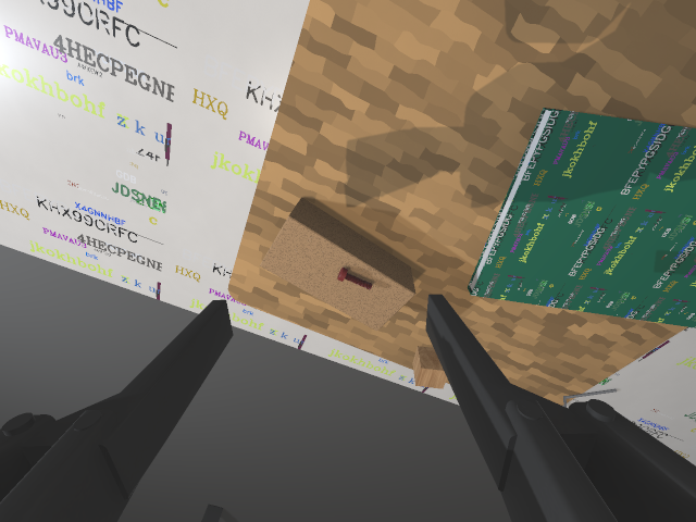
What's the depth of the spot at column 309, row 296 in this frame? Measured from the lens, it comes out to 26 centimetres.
The depth is 26 centimetres.
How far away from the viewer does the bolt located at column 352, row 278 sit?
It's 19.2 centimetres away.
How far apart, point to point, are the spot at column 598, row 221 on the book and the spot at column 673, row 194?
I get 4.1 centimetres.
